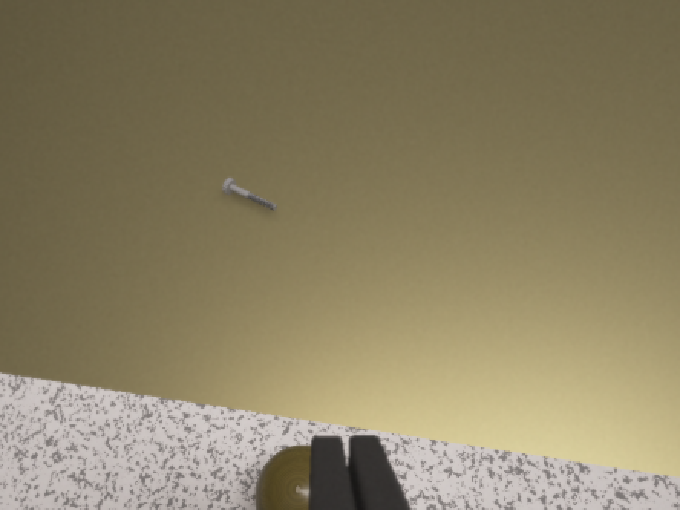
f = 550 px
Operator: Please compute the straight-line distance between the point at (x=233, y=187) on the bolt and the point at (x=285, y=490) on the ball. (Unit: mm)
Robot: 129 mm
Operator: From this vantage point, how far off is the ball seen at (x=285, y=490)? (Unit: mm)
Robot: 152 mm
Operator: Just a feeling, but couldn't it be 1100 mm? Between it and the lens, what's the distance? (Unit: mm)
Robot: 152 mm
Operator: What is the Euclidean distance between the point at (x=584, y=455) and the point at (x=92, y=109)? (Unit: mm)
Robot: 260 mm
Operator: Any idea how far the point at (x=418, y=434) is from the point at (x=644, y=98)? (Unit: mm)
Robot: 181 mm
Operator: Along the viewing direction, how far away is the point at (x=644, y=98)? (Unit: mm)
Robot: 255 mm
